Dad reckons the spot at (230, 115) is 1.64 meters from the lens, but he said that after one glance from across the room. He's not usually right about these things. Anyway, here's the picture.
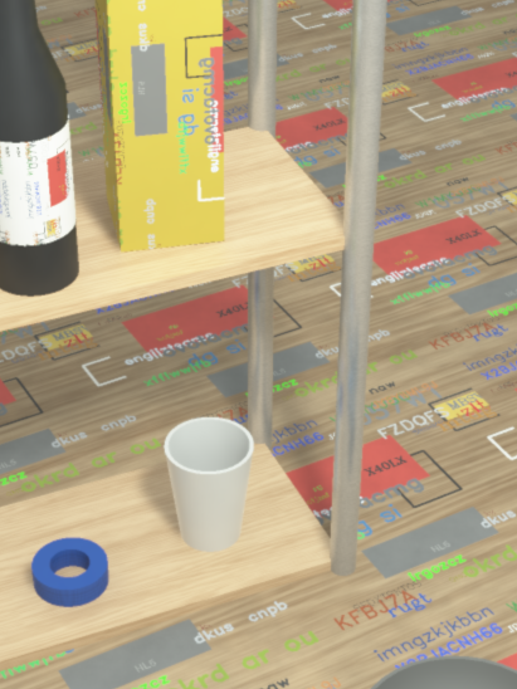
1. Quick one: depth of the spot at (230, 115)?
1.989 meters
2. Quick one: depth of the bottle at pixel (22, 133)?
1.055 meters
